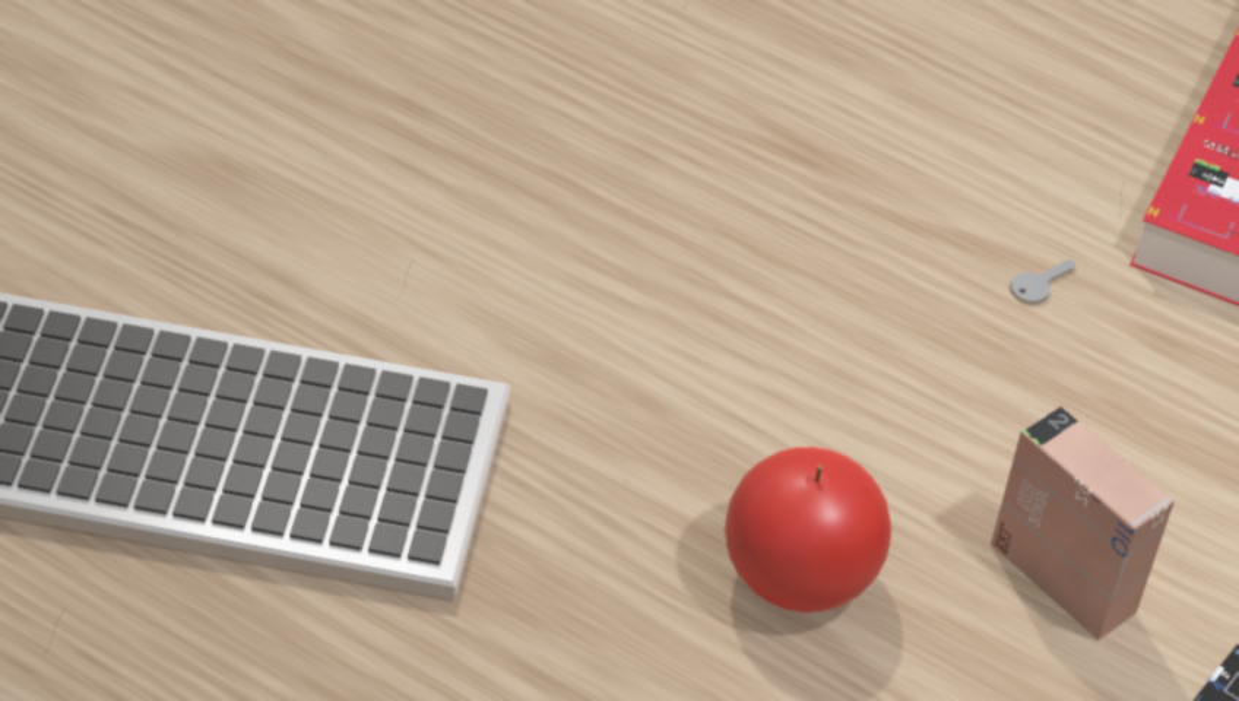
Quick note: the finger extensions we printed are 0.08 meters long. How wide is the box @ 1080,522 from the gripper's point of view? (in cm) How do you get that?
Depth: about 135.6 cm
Edge pixels: (1012, 465), (1146, 580)
Apparent size = sqrt((1146 - 1012)^2 + (580 - 465)^2) = 177 px
Focal length: about 2870 px
Real size = depth * apparent size / focal length = 135.6 * 177 / 2870 = 8.4 cm
